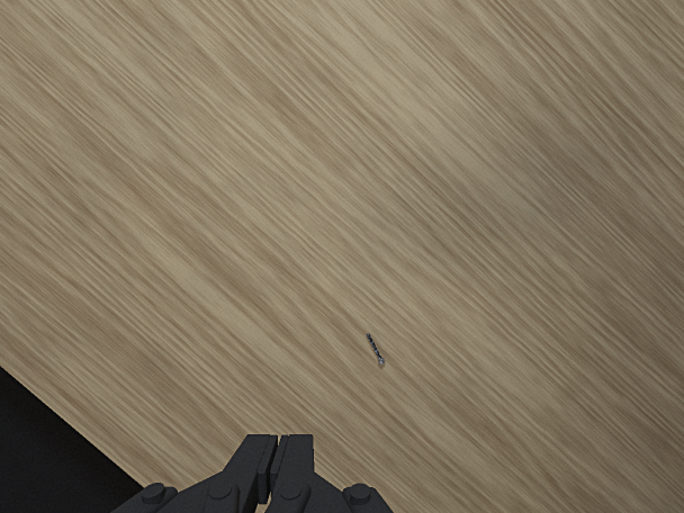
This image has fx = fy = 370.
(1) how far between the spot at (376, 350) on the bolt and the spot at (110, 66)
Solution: Approximately 11.9 inches.
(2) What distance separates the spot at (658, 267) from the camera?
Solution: Approximately 11.4 inches.
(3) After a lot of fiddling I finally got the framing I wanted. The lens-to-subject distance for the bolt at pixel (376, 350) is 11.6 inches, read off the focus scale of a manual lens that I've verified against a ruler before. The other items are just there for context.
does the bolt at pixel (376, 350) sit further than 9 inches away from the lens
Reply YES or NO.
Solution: YES.
